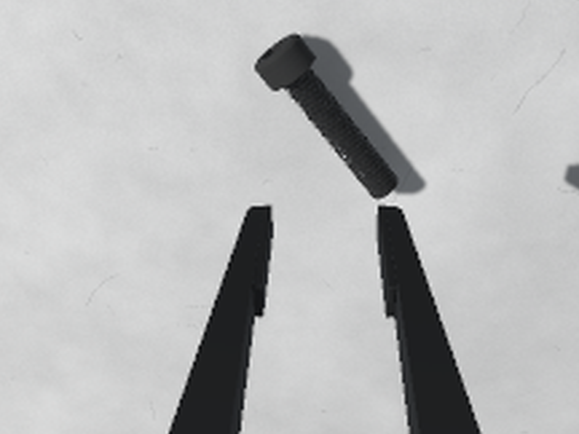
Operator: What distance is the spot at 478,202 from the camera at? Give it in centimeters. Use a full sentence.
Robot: The spot at 478,202 has a depth from the camera of 18.6 cm.
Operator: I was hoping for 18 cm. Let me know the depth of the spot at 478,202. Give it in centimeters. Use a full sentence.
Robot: The spot at 478,202 sits 18.6 cm from the camera.
